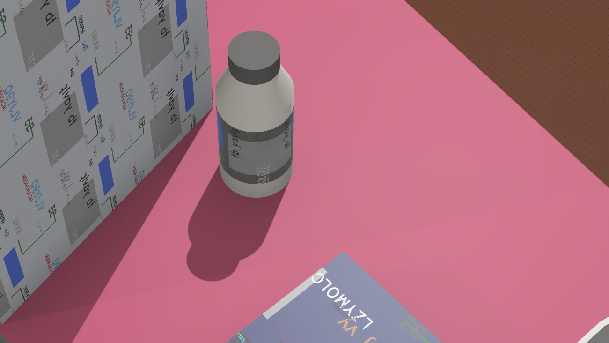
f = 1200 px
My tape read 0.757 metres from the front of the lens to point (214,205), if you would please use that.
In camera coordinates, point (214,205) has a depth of 0.757 metres.
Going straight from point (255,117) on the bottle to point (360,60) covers 0.158 metres.
